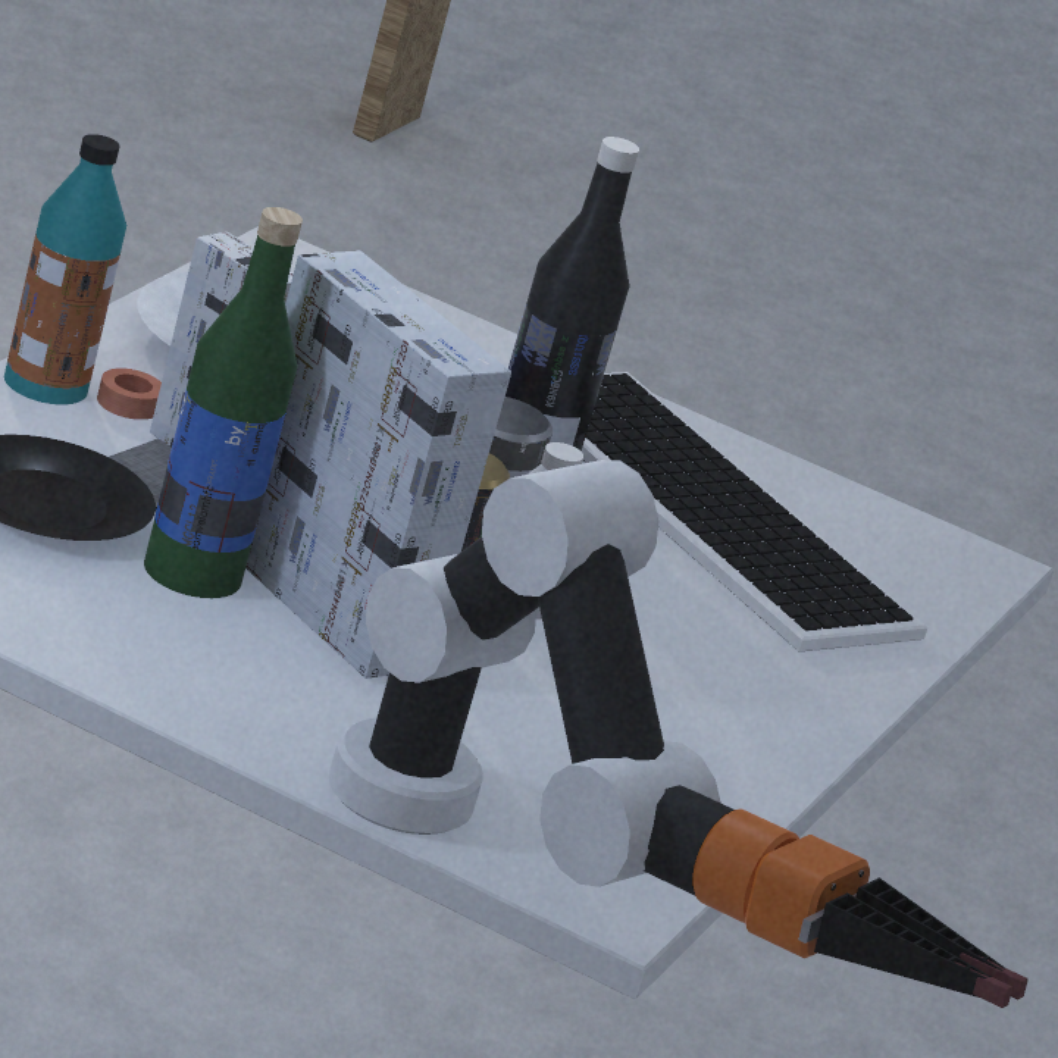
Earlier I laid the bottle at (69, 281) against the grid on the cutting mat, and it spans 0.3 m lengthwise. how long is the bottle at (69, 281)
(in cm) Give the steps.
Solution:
Physical size ≈ 30.0 cm (from the question)
So the length is 30.0 cm.
